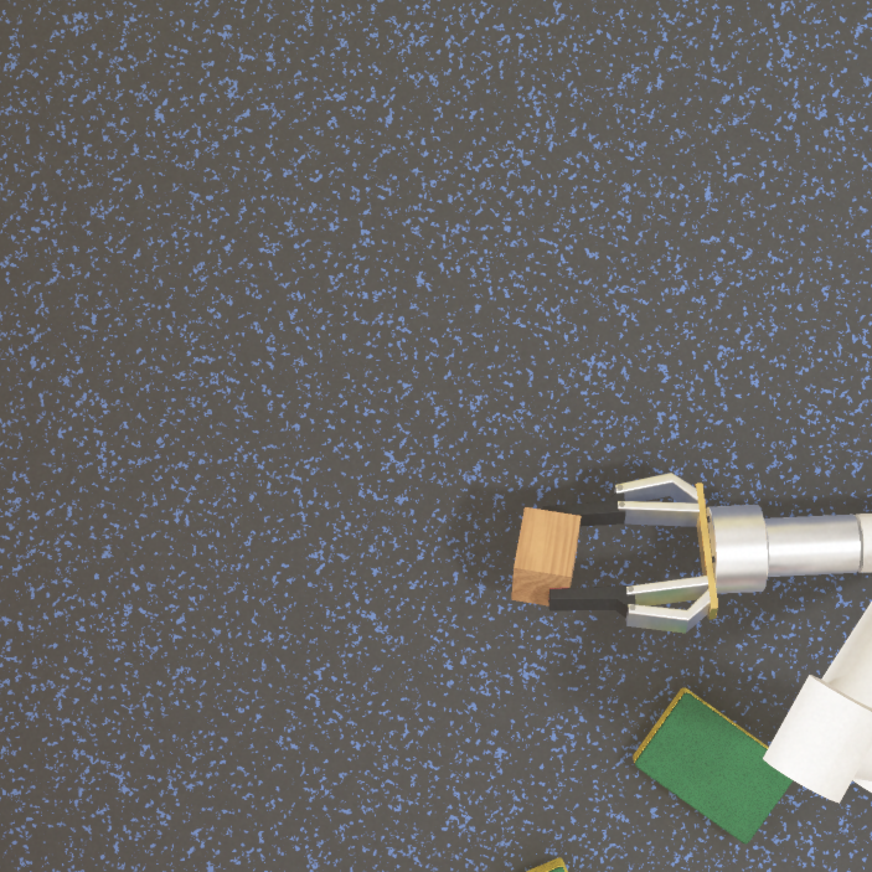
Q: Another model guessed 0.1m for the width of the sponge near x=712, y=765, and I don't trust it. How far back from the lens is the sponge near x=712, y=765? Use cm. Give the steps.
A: True size ≈ 7.2 cm
Edges: (687, 803), (741, 728)
Apparent size = √((741 - 687)² + (803 - 728)²) = 92 px
Focal length ≈ 2350 px
Distance from the camera = focal length · true size / apparent size = 2350 · 7.2 / 92 = 183.9 cm
